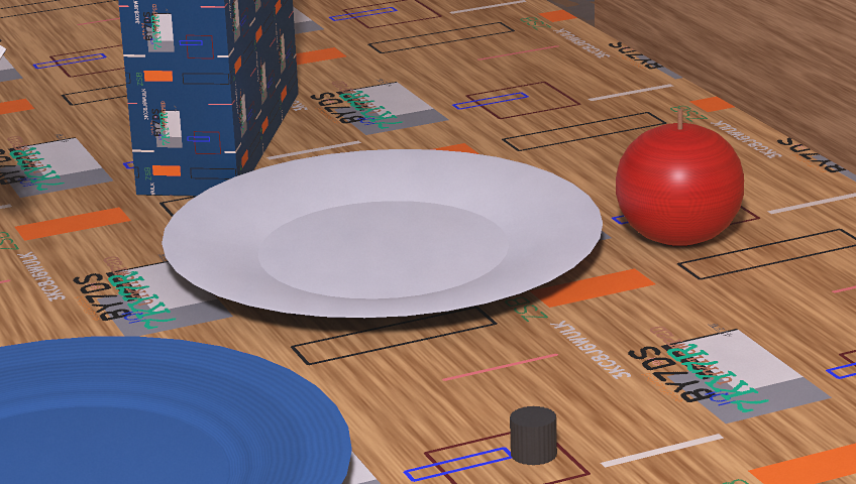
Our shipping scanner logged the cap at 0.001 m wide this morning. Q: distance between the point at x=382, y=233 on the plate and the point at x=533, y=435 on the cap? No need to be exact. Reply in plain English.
0.26 m or so.

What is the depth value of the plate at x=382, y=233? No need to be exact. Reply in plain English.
It's roughly 1.17 m from the lens.

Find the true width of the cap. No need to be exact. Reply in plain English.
About 0.02 m, going by the photo. Is 0.001 m a typo?

